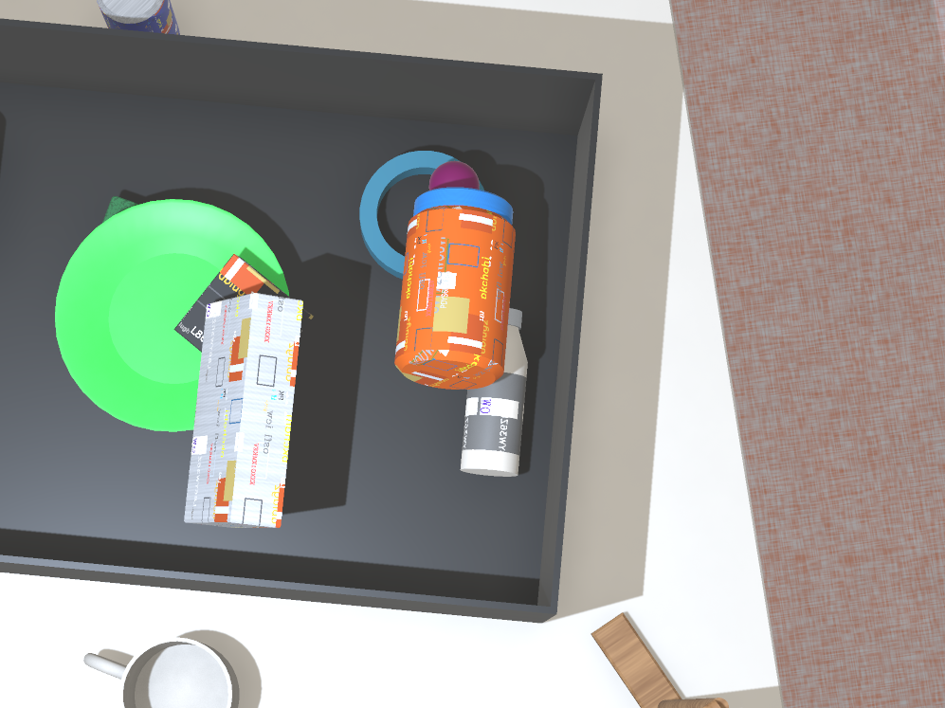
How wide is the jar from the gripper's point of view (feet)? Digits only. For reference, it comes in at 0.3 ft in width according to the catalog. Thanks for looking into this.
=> 0.3
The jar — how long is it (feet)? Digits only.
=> 0.6
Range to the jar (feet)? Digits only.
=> 6.3
